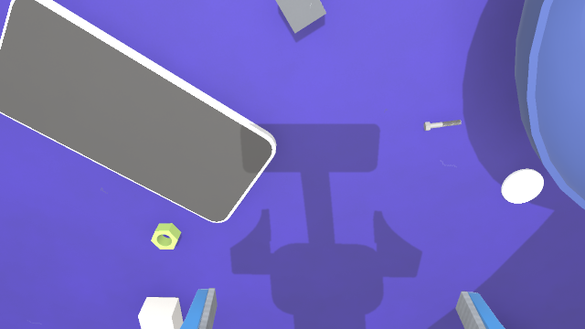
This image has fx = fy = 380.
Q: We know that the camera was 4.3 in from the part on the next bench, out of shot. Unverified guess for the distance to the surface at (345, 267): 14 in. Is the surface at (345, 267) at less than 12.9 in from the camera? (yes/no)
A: yes
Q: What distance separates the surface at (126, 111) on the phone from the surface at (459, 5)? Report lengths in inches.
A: They're about 7.3 in apart.
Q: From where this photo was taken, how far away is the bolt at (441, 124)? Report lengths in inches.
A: Its depth is about 8.4 in.
